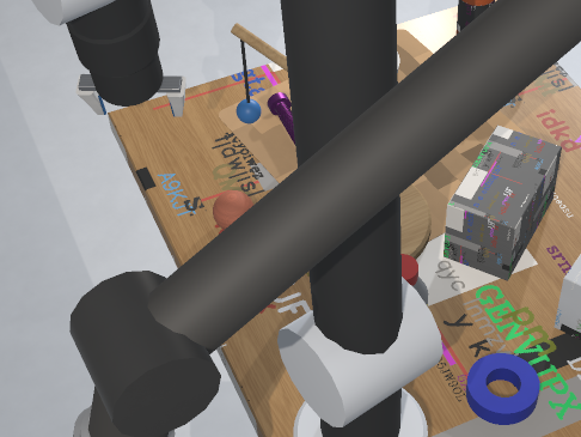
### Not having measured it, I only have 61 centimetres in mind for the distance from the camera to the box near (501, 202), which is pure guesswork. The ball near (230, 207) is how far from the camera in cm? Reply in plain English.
The distance from the camera to the ball near (230, 207) is 119 centimetres.

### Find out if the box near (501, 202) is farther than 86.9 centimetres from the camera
yes

